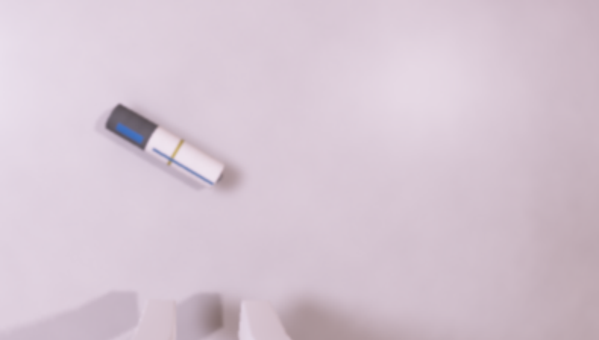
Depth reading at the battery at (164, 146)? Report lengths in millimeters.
148mm
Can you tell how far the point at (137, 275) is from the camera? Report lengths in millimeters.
158mm
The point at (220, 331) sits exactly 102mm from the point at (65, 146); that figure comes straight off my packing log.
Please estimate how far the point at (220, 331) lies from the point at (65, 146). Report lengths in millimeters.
102mm
